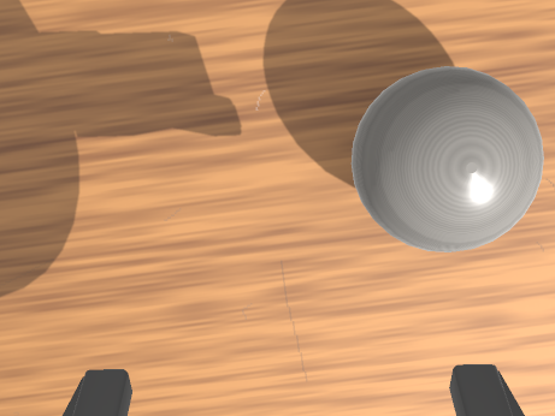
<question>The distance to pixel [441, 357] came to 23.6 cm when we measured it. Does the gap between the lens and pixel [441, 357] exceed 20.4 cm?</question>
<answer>Yes</answer>
